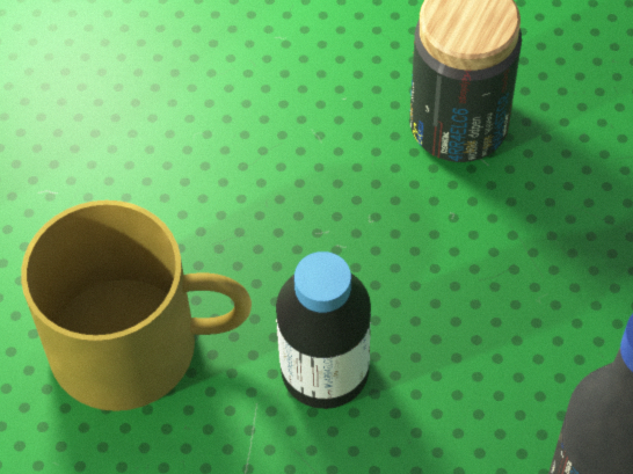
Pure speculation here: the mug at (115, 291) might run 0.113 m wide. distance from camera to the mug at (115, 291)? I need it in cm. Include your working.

True size ≈ 12.1 cm
Opposite edges: (46, 223), (185, 371)
Size in pixels = √((185 − 46)² + (371 − 223)²) = 203 px
Focal length ≈ 1640 px
Depth = focal length × true size / size in pixels = 1640 × 12.1 / 203 = 97.8 cm
